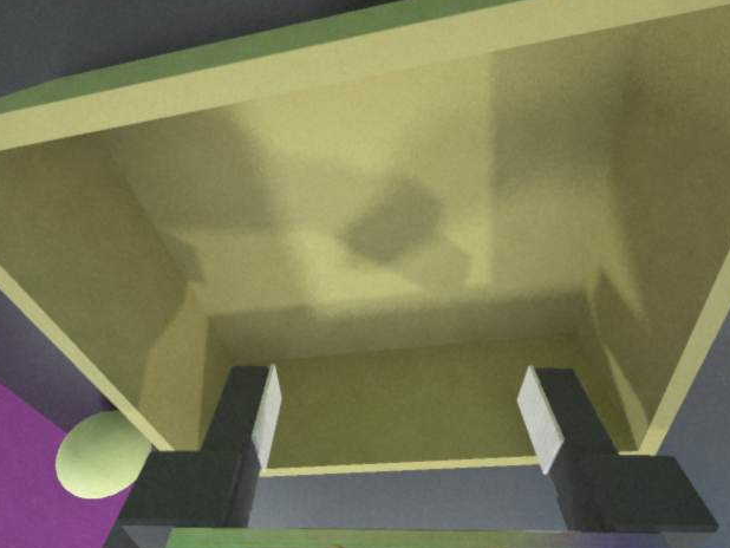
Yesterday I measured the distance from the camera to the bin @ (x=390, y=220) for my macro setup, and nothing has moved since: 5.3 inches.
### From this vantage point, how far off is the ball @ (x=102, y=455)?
about 7.6 inches

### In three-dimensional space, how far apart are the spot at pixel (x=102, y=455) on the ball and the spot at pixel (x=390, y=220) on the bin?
about 7.2 inches

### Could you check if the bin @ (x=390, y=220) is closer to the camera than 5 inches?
no

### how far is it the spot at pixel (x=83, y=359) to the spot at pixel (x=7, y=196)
about 1.8 inches

